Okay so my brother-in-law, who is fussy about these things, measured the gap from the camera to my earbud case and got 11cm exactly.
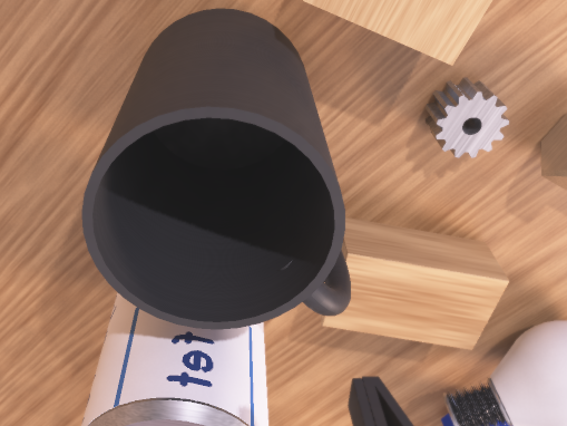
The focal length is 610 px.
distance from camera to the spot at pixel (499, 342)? 34.5cm
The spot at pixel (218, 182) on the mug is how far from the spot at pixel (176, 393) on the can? 10.2cm
